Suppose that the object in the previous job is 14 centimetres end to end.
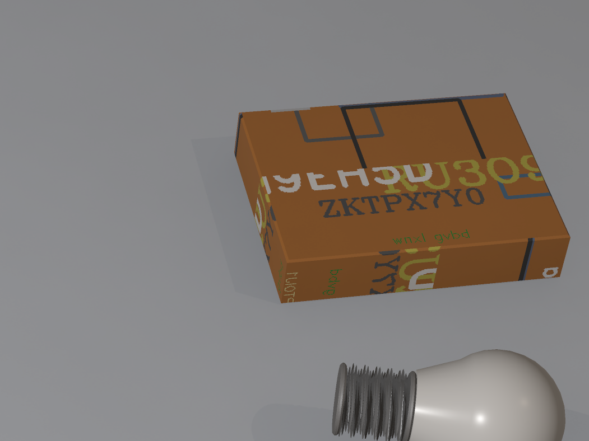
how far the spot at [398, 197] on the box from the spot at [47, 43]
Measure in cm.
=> The Euclidean distance from the spot at [398, 197] on the box to the spot at [47, 43] measures 17.3 centimetres.
